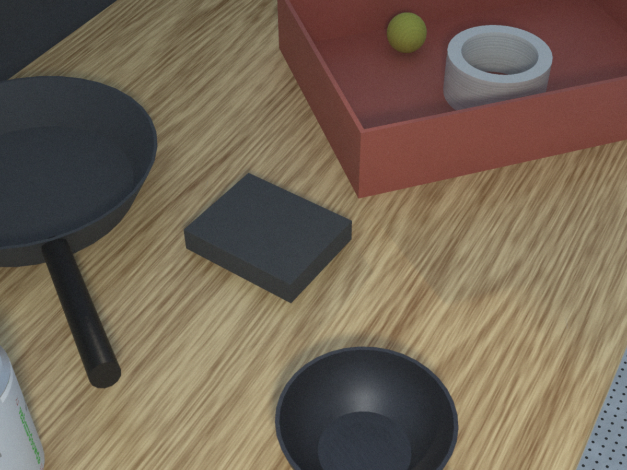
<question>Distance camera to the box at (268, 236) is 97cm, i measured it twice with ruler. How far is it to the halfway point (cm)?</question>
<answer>48.5</answer>
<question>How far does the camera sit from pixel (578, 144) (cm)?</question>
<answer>110.9</answer>
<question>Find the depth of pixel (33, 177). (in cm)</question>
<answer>107.8</answer>
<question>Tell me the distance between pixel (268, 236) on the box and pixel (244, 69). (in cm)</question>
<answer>35.7</answer>
